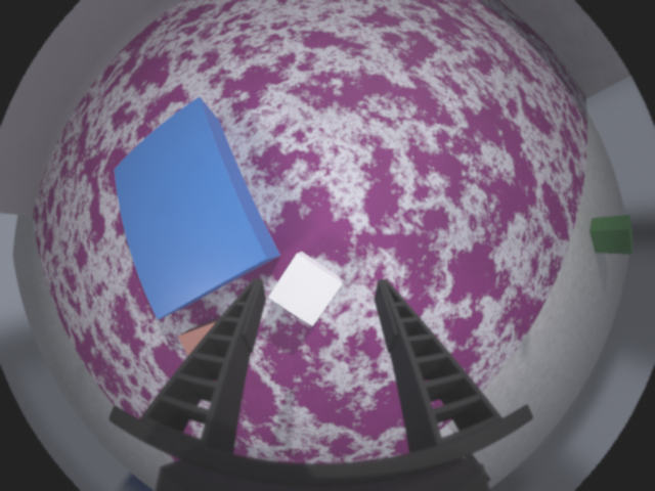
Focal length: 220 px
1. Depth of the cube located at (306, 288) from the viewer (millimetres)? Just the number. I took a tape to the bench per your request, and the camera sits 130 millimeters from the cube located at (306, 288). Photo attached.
130
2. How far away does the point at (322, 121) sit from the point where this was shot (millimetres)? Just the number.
163
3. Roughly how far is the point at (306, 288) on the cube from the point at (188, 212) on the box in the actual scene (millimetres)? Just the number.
91
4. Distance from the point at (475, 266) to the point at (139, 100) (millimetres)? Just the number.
429
